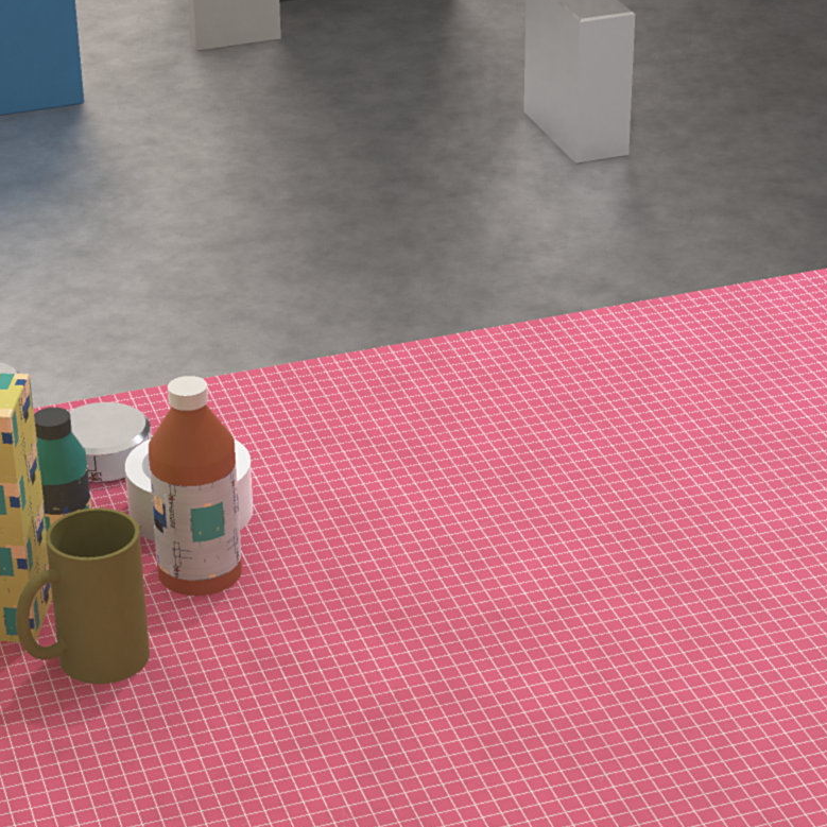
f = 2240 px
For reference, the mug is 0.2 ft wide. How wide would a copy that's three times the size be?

0.6 ft

